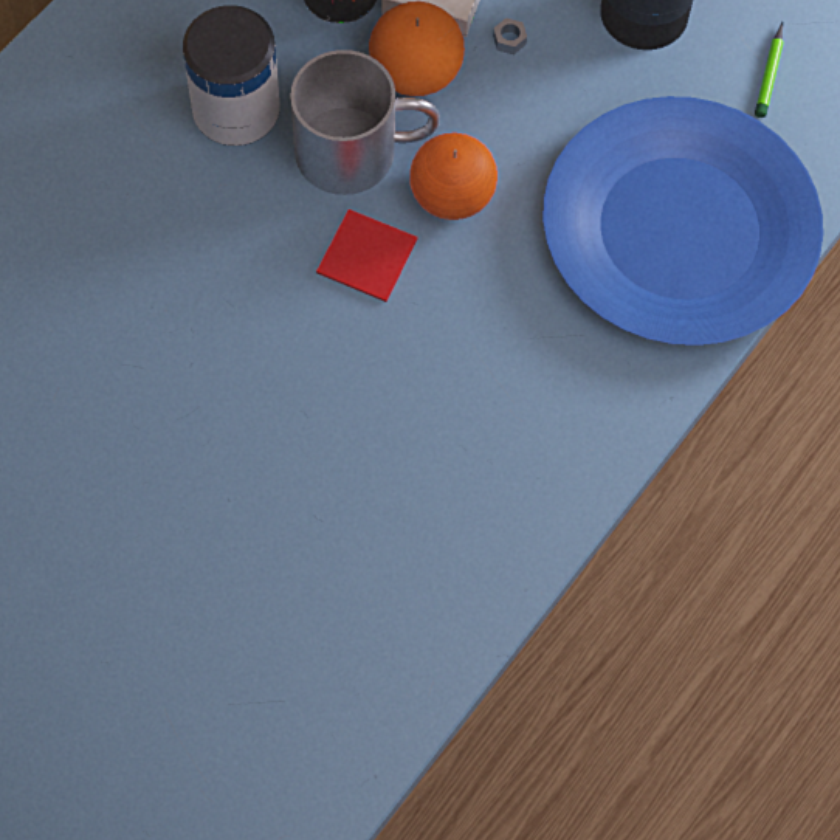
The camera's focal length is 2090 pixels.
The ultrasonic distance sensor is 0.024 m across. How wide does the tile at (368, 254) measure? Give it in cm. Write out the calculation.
Depth: about 169.9 cm
Endpoints: (332, 240), (402, 270)
Size in pixels = sqrt((402 - 332)^2 + (270 - 240)^2) = 76 px
Real size = depth * size in pixels / focal length = 169.9 * 76 / 2090 = 6.2 cm
